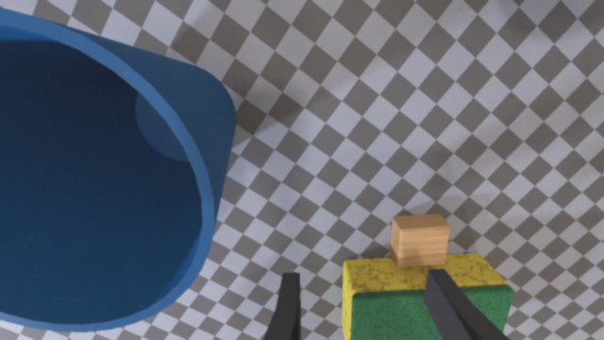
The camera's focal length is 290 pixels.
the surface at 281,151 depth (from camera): 7 in
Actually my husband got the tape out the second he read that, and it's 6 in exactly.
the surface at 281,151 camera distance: 6 in
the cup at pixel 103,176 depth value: 4 in
